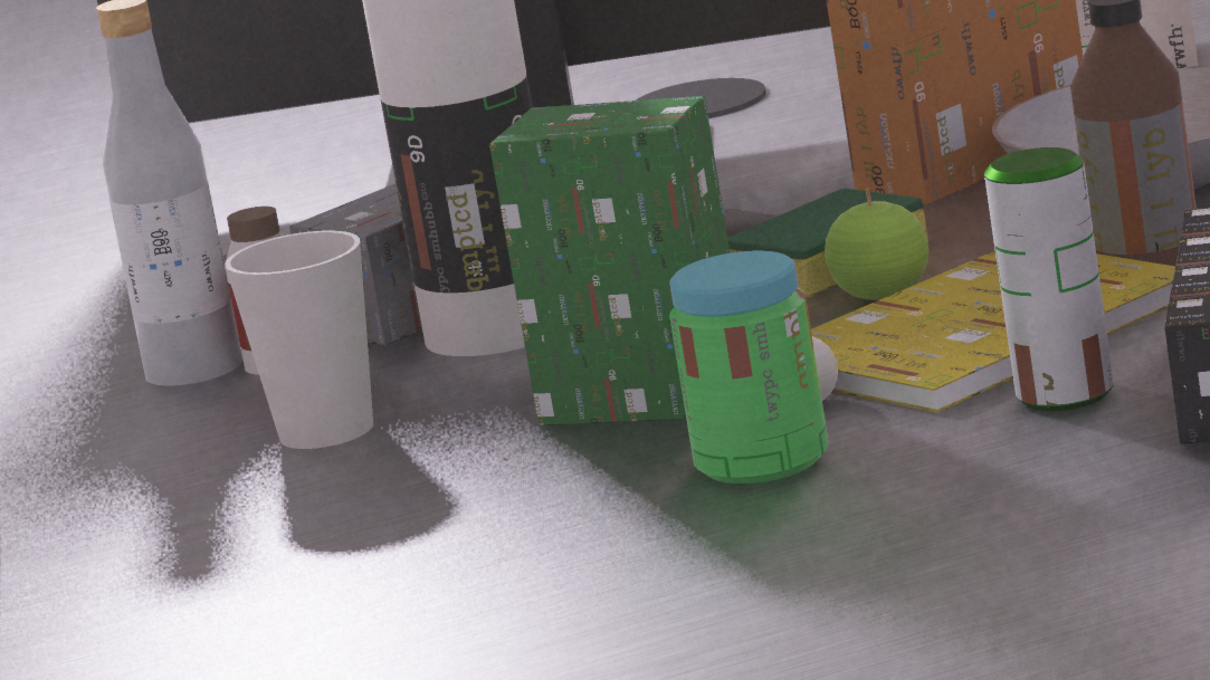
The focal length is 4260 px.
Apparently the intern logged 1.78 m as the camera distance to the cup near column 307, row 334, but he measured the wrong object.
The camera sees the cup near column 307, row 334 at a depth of 2.39 m.
